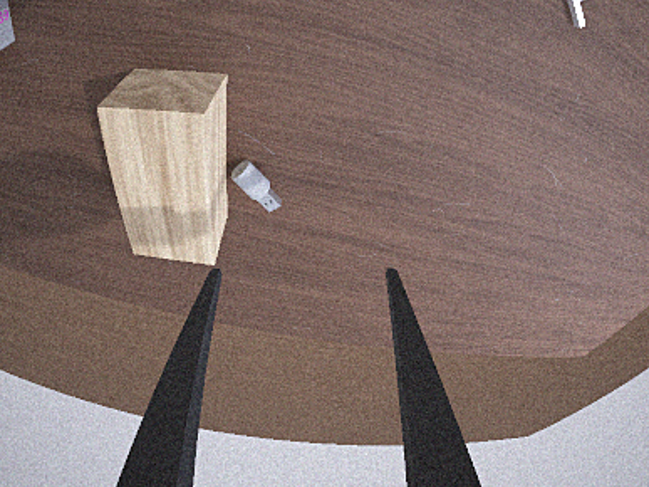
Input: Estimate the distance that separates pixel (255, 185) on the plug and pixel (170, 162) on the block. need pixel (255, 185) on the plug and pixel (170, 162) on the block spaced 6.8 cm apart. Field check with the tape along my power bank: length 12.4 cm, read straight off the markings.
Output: ~5.2 cm
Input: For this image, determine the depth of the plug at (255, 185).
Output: ~19.1 cm
